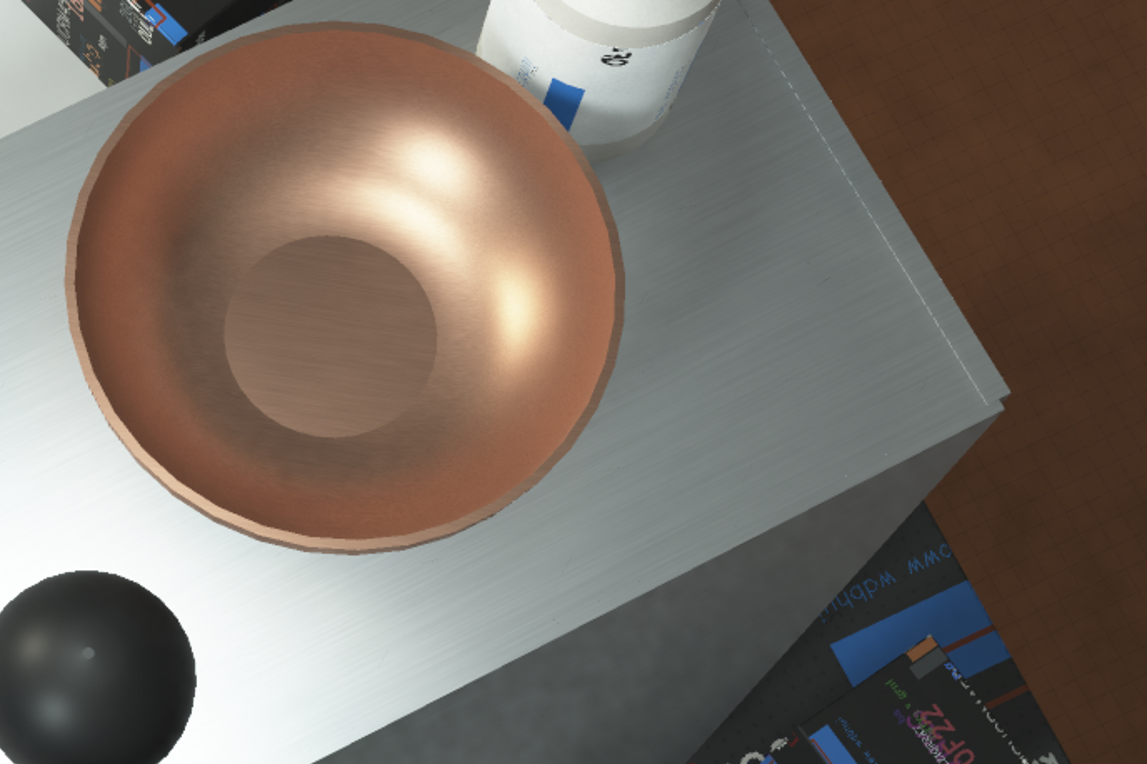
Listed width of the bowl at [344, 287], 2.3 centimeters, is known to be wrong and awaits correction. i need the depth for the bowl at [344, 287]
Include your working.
True span ≈ 16.2 cm
Opposite edges: (101, 408), (588, 164)
Span in pixels = sqrt((588 - 101)^2 + (408 - 164)^2) = 545 px
Focal length ≈ 3290 px
Distance = focal length * true span / span in pixels = 3290 * 16.2 / 545 = 97.8 cm
